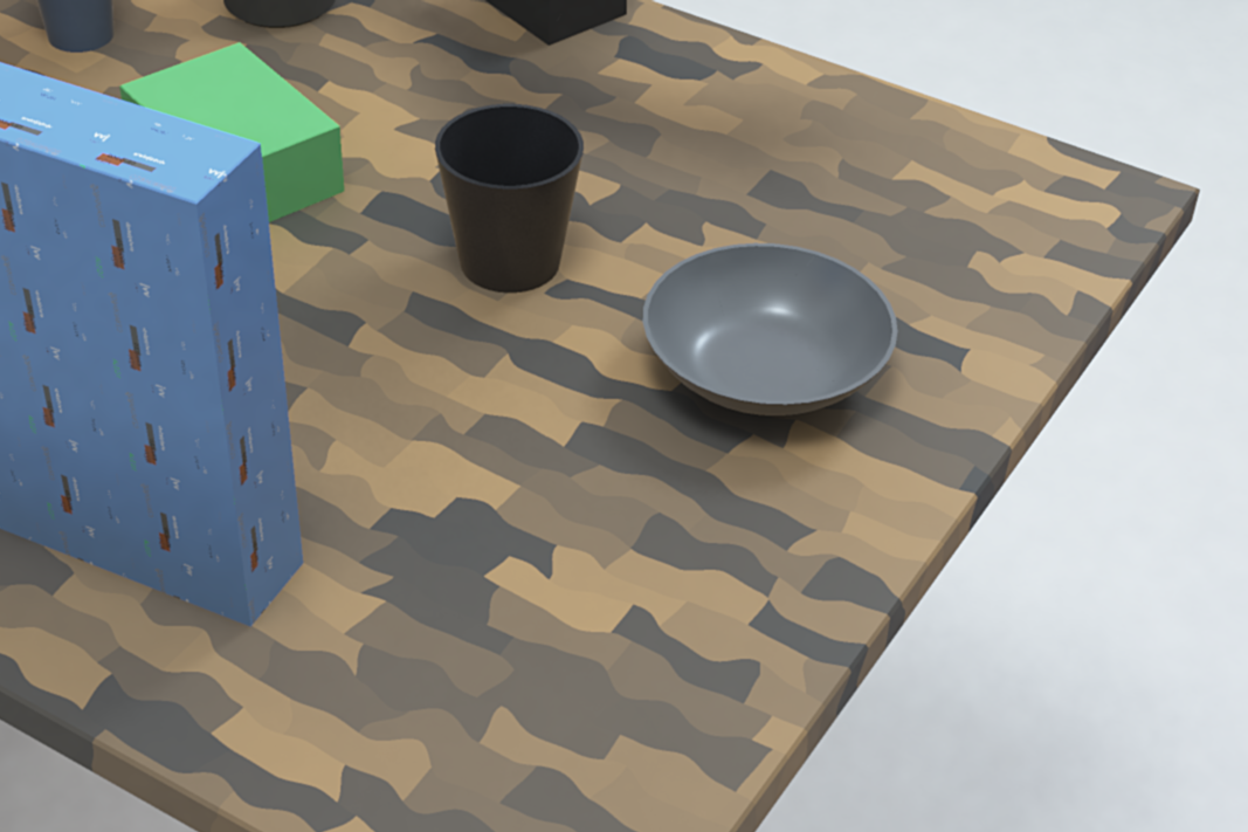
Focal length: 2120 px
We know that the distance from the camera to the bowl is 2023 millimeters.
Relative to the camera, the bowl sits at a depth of 2023 millimeters.
